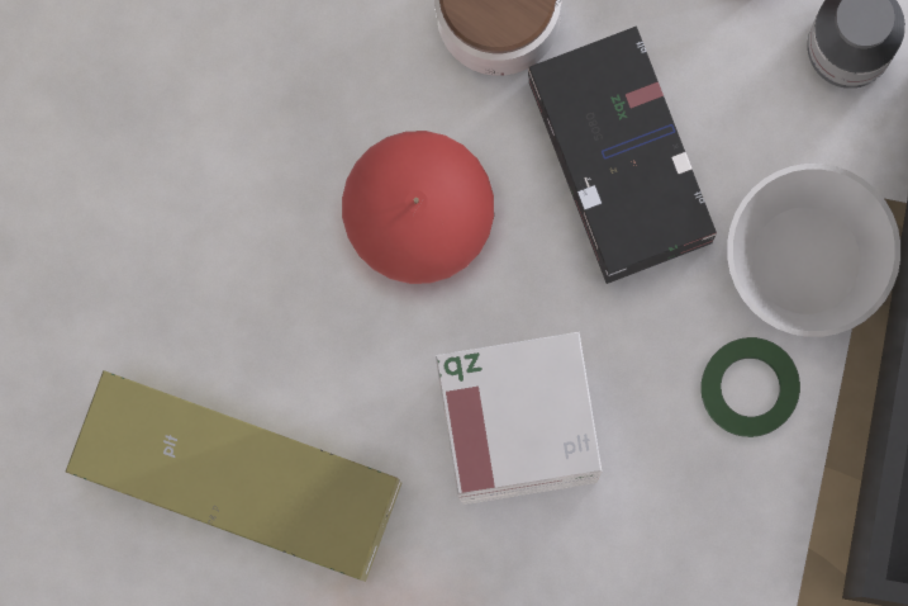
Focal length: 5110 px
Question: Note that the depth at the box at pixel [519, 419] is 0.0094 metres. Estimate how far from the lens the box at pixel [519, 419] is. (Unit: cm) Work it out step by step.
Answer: 0.0094 metres can't be right, so I'll go by the picture.
Actual size ≈ 7.3 cm
Endpoints: (447, 430), (590, 406)
Size in pixels = √((590 − 447)² + (430 − 406)²) = 145 px
Depth = focal length × actual size / size in pixels = 5110 × 7.3 / 145 = 257.3 cm
